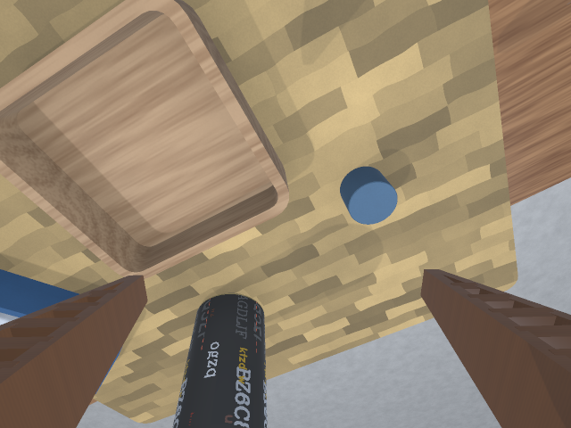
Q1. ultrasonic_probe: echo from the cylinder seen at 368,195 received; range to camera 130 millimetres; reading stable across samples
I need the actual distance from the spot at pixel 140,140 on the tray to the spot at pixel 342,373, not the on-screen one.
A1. The segment joining the spot at pixel 140,140 on the tray and the spot at pixel 342,373 has a length of 1659 millimetres.

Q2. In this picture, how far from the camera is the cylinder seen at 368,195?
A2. Seen from the camera, the cylinder seen at 368,195 lies at a depth of 130 millimetres.

